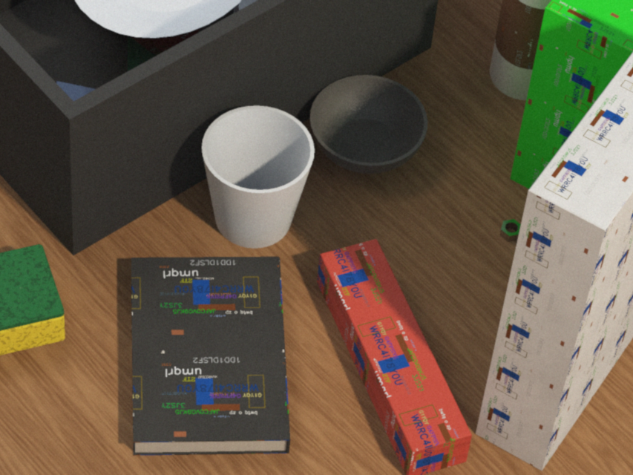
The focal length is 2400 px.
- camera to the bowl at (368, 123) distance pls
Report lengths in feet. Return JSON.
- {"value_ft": 6.6}
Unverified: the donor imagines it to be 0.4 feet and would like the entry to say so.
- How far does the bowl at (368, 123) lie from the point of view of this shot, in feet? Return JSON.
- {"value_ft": 6.6}
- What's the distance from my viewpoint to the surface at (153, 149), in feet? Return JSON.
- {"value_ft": 6.2}
